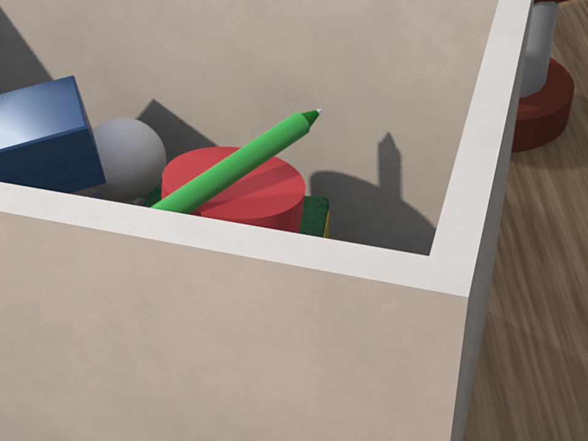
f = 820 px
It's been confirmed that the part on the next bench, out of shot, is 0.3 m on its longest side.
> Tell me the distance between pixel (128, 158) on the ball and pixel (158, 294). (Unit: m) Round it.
0.18 m.
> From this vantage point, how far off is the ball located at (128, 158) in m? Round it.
0.4 m.
